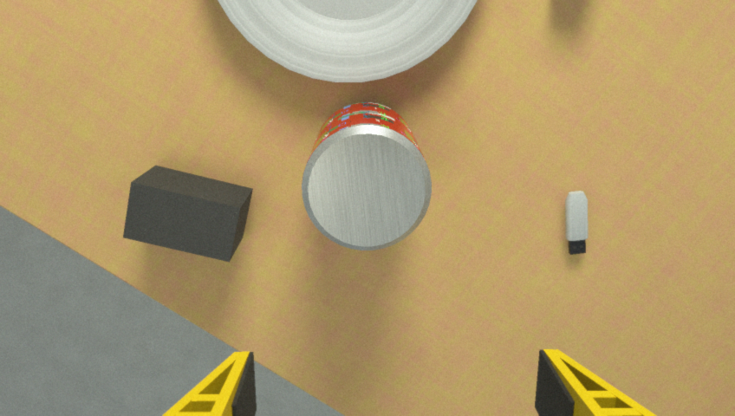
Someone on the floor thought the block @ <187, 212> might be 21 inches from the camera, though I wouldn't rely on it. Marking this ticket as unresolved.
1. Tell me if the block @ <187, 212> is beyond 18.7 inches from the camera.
No.
